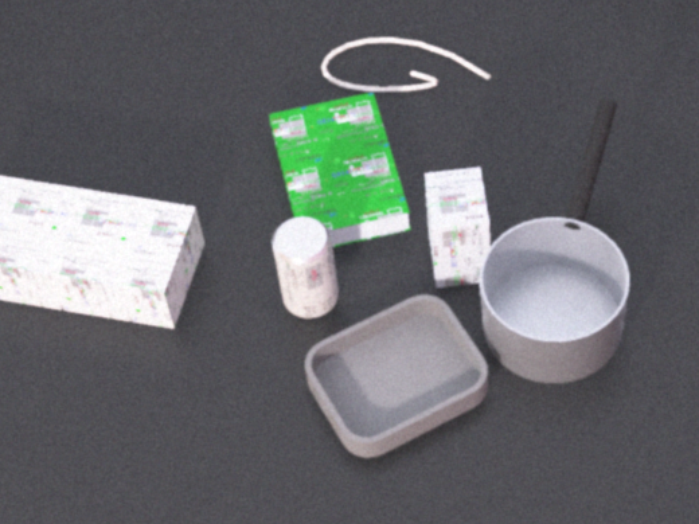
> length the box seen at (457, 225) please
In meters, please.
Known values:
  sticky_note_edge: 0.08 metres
0.14 metres
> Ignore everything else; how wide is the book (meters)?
0.13 metres
